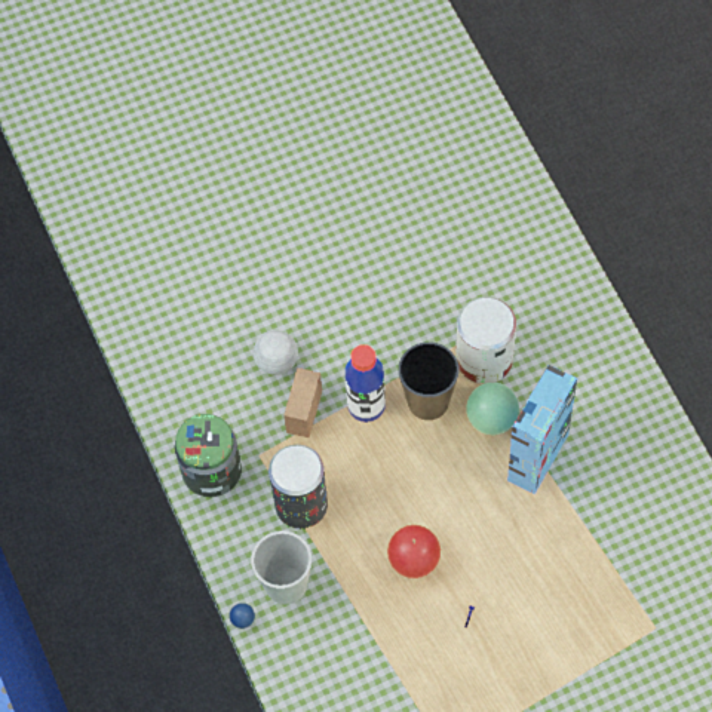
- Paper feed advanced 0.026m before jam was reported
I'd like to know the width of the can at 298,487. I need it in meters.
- around 0.06m
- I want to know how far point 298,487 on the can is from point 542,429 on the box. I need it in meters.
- around 0.3m
